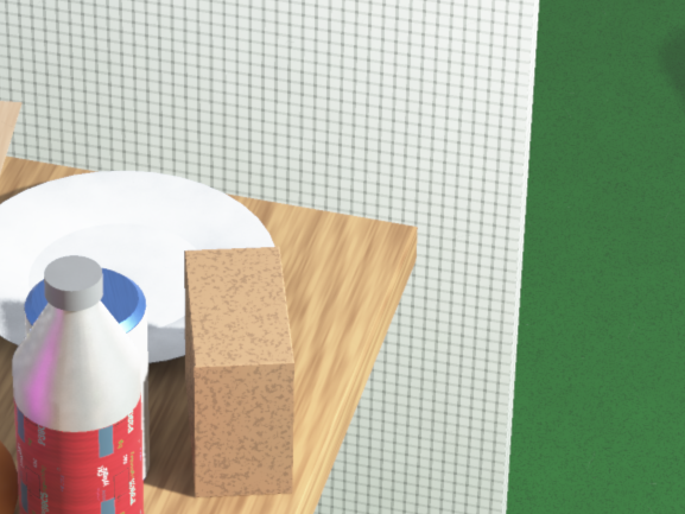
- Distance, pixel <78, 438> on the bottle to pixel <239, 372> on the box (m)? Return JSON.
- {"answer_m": 0.12}
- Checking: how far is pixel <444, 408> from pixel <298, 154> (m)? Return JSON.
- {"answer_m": 0.24}
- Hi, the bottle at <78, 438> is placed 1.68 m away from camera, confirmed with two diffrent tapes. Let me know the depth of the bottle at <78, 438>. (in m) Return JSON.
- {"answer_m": 1.68}
